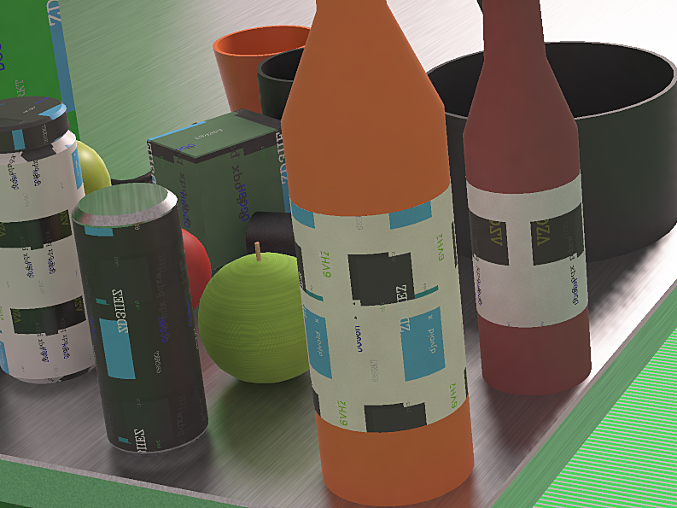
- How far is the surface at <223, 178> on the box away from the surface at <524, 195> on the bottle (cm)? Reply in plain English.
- Straight line: 28.9 cm.
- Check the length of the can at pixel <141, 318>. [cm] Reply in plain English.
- around 14 cm
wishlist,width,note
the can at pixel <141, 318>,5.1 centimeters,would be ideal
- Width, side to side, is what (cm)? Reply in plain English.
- Approximately 5.2 cm.
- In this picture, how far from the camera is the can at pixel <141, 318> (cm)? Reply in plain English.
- That's 90.9 cm.
